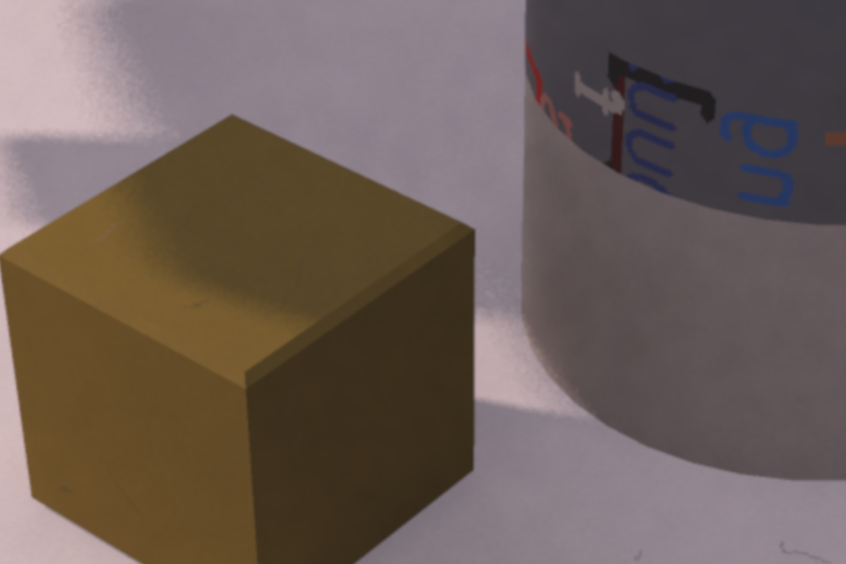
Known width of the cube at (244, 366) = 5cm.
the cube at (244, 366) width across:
5cm
